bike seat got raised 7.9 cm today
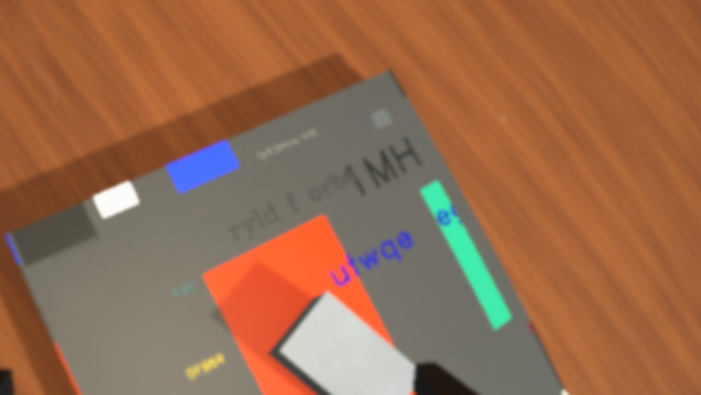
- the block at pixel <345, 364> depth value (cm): 23.4
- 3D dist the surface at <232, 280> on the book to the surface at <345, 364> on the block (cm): 5
